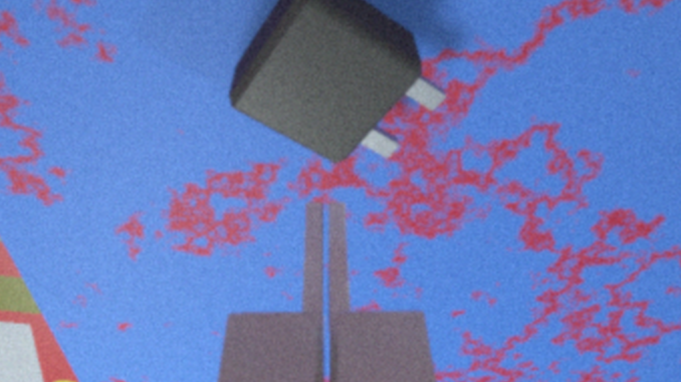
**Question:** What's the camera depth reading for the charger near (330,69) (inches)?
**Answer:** That's 5.7 inches.

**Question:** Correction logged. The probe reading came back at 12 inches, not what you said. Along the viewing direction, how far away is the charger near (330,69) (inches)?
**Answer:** 12 inches.

